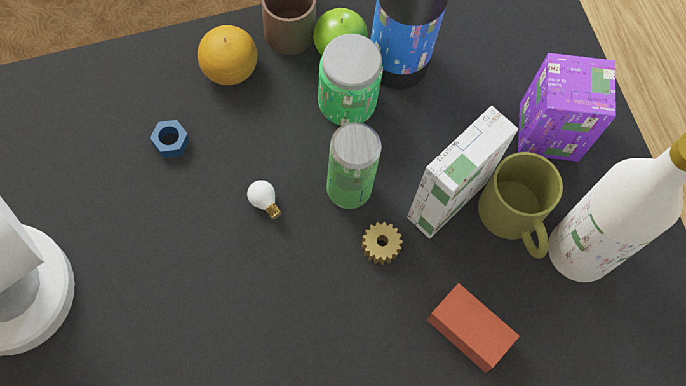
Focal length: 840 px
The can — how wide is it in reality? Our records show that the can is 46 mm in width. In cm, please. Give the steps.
Physical size = 4.6 cm (as stated)
So the width is 4.6 cm.
